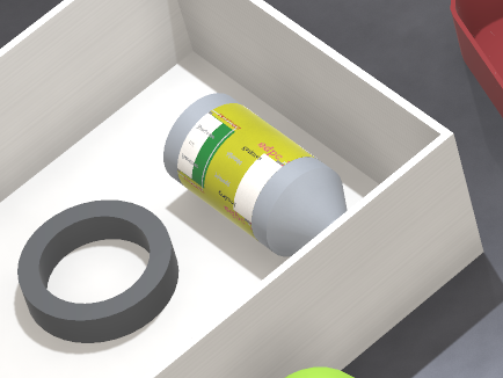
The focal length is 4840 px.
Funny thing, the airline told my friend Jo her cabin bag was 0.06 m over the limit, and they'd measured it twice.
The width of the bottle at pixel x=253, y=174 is 0.07 m.
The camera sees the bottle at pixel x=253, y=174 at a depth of 3.22 m.
